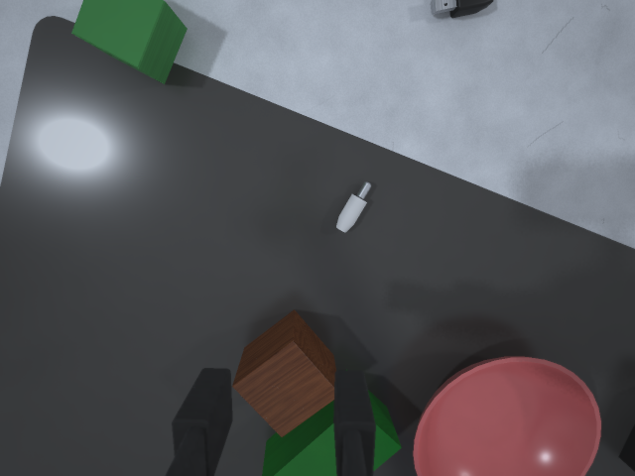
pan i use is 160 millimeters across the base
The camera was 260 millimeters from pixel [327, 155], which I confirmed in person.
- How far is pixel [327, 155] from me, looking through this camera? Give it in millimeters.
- 260 millimeters
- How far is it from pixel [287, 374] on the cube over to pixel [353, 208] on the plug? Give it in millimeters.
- 126 millimeters
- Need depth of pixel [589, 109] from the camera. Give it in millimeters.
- 263 millimeters
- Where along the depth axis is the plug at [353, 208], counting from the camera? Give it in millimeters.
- 256 millimeters
